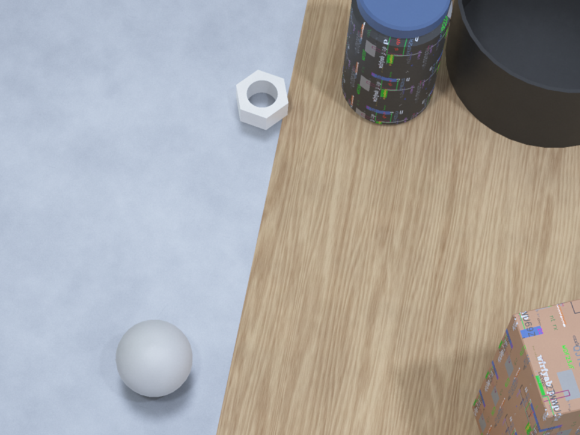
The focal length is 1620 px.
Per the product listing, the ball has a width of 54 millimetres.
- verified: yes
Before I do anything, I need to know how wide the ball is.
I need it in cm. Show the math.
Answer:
Physical size = 5.4 cm (as stated)
There's nothing to calculate: the width is 5.4 cm.
